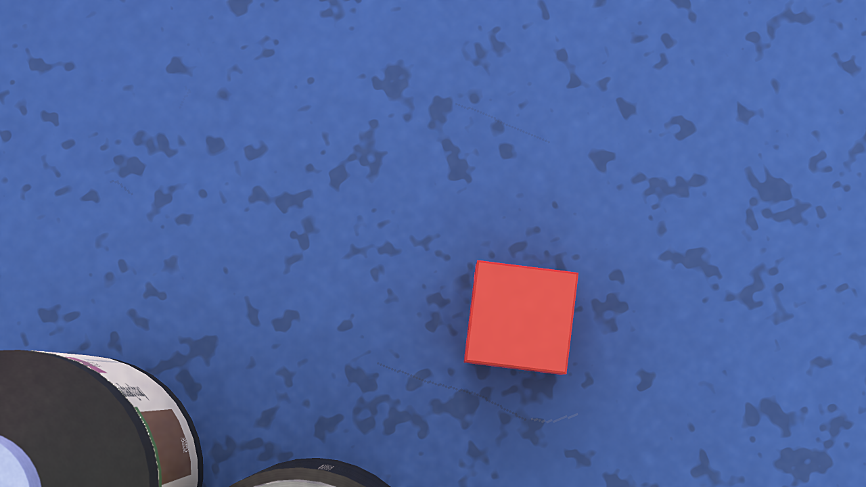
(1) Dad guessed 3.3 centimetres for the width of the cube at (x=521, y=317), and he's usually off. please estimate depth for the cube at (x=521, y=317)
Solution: 59.1 centimetres
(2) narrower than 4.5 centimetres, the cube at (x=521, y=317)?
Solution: yes
